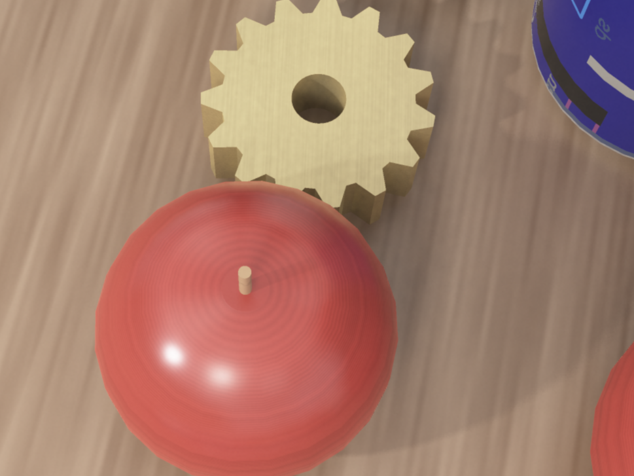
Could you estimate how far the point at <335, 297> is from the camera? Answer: Looks like 27.2 cm.
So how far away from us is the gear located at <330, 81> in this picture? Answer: Depth: 33.2 cm.
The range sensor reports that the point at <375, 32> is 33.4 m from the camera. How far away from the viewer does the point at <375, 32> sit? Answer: Roughly 33.4 cm. The 33.4 m figure must have the wrong number or unit.
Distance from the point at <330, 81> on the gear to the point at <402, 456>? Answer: Somewhere around 9.2 cm.
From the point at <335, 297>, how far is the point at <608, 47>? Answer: Around 9.1 cm, point to point.
